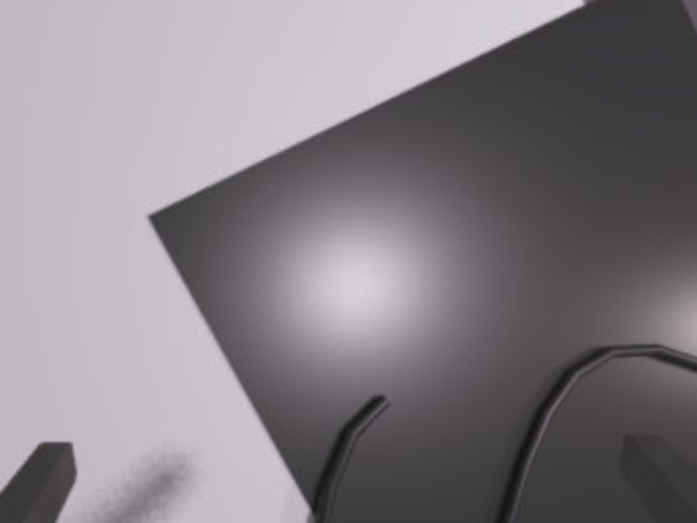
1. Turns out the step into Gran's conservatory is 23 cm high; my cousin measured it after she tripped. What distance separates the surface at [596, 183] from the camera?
29.5 cm
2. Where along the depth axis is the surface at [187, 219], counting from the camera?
21.2 cm
